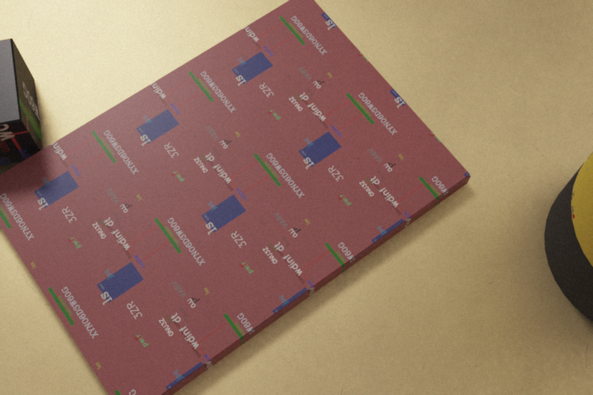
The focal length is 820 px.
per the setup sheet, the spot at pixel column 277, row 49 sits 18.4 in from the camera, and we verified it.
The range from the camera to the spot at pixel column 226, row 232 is 16.7 in.
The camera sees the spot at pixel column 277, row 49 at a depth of 18.4 in.
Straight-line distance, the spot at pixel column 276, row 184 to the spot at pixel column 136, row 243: 3.1 in.
